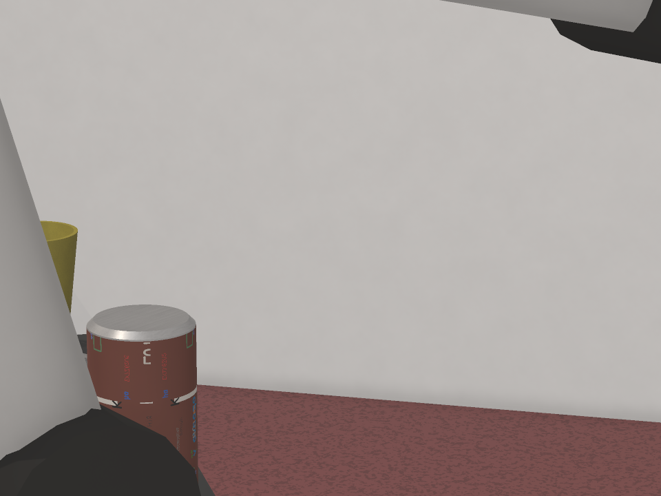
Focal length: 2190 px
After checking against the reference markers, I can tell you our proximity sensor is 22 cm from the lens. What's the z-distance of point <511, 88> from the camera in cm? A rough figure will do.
393 cm
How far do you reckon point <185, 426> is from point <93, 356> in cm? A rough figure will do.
7 cm
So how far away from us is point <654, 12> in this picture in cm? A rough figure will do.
95 cm
